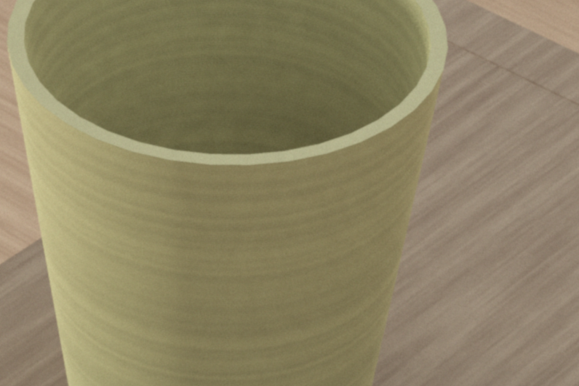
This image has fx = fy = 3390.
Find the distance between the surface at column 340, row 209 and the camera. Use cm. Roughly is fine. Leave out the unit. 59
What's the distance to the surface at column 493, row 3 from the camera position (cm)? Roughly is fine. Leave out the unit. 173
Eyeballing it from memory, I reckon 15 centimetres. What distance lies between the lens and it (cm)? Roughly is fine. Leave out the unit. 173
